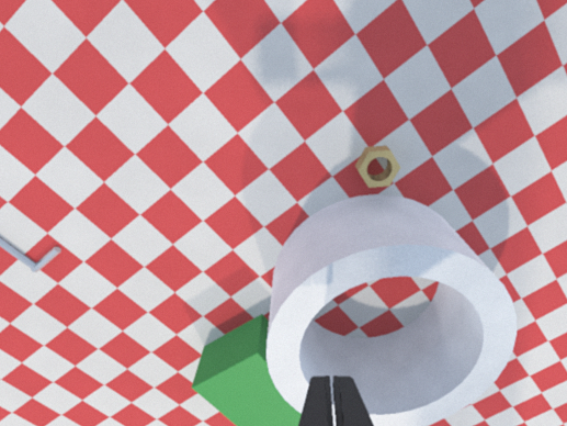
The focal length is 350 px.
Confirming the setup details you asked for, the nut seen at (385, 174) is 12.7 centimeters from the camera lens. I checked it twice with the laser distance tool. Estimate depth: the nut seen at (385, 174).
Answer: No need to estimate: it's 12.7 centimeters.
